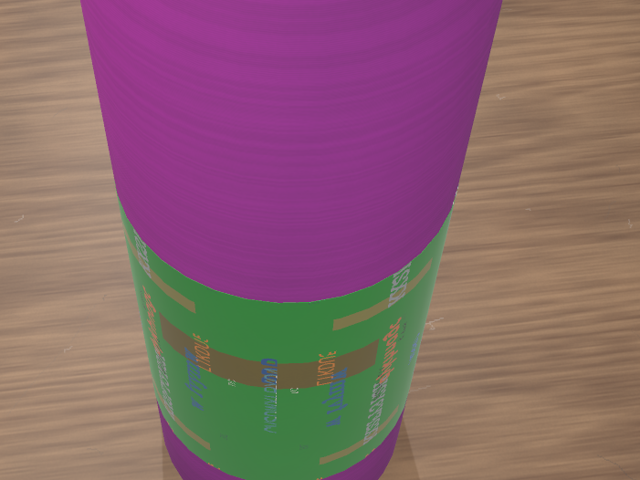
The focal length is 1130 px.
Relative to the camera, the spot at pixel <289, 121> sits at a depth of 8in.
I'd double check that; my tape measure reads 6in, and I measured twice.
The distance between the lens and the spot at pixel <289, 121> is 6in.
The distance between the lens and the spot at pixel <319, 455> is 10in.
